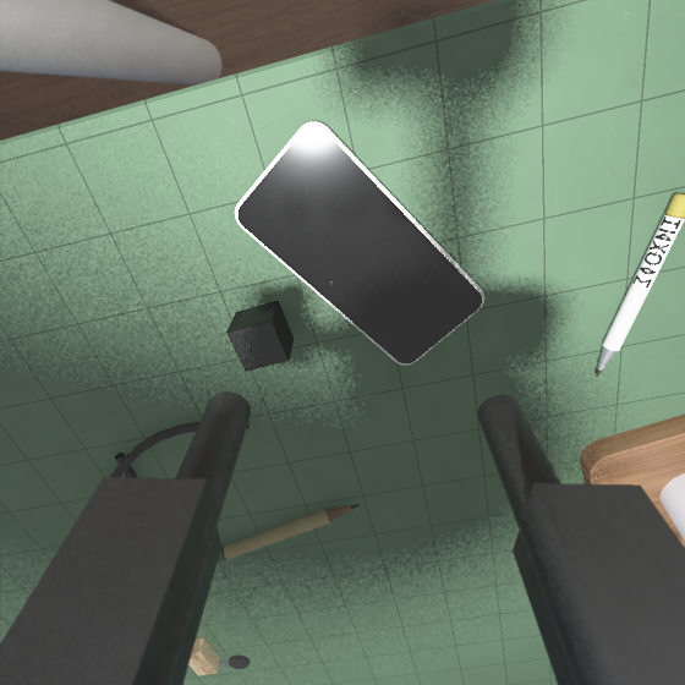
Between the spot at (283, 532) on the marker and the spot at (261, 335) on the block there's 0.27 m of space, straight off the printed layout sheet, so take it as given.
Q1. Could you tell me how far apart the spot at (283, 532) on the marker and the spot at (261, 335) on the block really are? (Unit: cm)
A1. 27 centimeters

